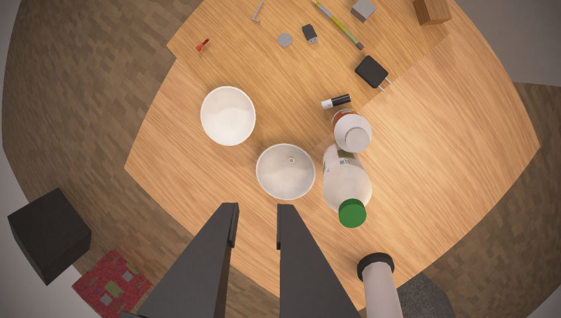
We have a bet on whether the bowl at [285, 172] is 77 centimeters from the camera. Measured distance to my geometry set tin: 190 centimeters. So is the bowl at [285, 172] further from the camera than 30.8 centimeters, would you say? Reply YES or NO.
YES
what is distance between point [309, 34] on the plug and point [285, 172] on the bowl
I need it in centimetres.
25.5 centimeters
